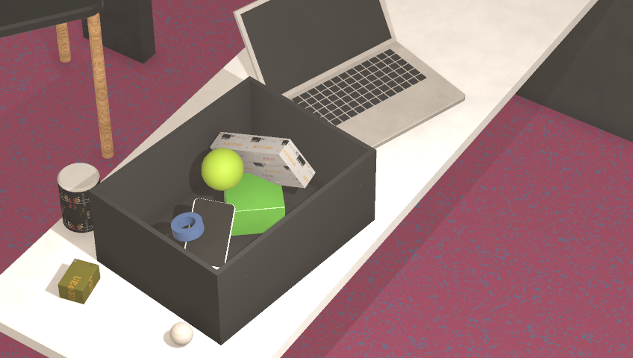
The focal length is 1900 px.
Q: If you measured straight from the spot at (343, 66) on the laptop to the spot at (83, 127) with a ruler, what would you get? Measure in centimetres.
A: The direct distance between the spot at (343, 66) on the laptop and the spot at (83, 127) works out to 109 cm.
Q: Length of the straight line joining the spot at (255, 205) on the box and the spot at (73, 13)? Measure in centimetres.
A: In the real scene, the spot at (255, 205) on the box and the spot at (73, 13) are separated by 103 cm, point to point.
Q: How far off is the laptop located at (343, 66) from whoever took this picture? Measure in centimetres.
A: The laptop located at (343, 66) sits 369 cm from the camera.
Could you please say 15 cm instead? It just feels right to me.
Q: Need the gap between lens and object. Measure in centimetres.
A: The laptop located at (343, 66) sits 369 cm from the camera.
